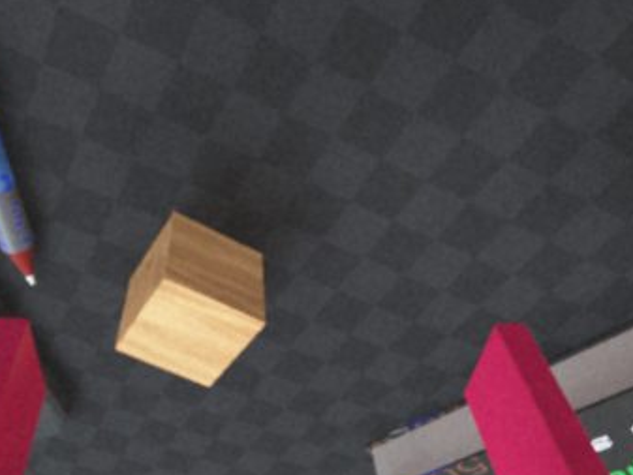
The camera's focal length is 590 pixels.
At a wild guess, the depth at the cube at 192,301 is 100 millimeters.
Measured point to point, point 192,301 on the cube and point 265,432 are 81 millimeters apart.
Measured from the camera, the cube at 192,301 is 116 millimeters away.
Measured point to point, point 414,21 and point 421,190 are 36 millimeters apart.
